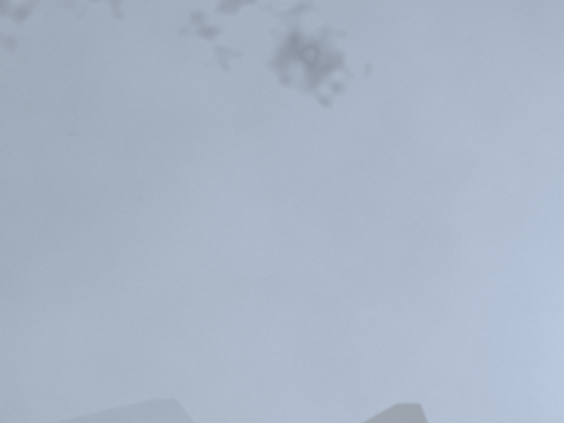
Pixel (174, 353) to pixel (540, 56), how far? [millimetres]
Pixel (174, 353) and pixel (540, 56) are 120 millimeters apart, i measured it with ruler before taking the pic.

120

